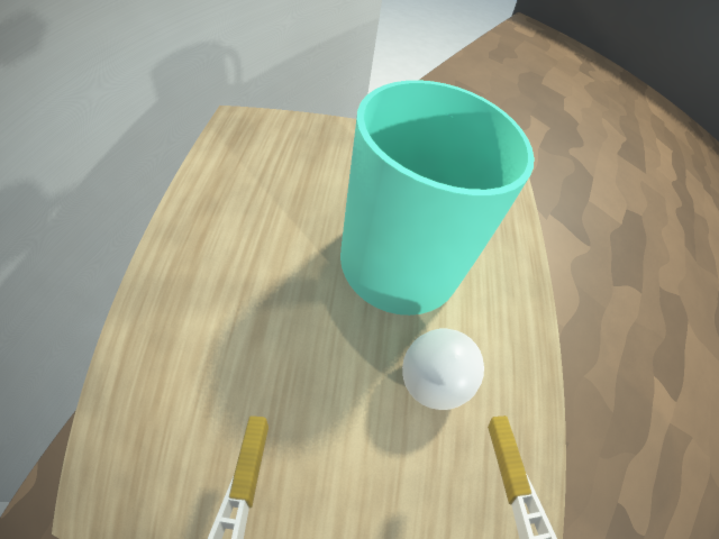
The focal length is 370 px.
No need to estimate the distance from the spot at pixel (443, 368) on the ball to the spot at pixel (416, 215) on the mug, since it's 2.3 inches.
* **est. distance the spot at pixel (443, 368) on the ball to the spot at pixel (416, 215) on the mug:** 2.3 inches
